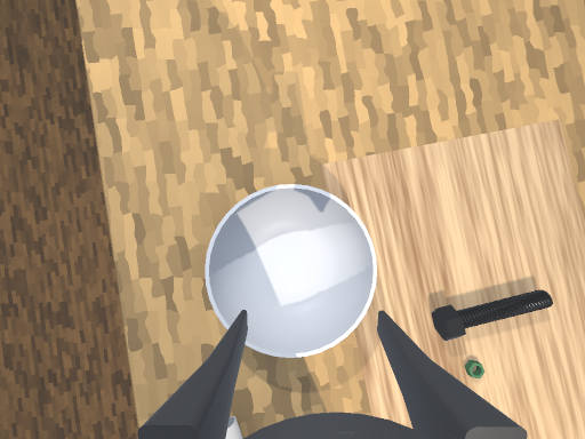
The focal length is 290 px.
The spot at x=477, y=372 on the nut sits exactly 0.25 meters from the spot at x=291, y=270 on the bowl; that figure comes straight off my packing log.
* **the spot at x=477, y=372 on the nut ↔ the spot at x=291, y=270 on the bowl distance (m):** 0.25
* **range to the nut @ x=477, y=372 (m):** 0.35
